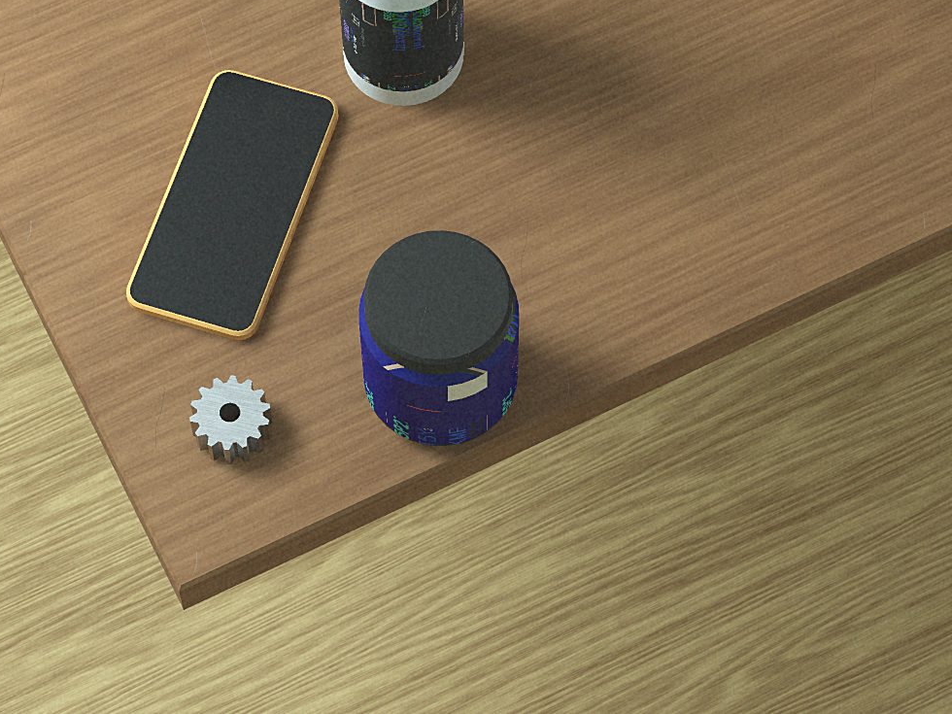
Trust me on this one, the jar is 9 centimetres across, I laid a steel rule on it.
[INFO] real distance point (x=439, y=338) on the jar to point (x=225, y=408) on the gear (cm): 16
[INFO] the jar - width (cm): 9
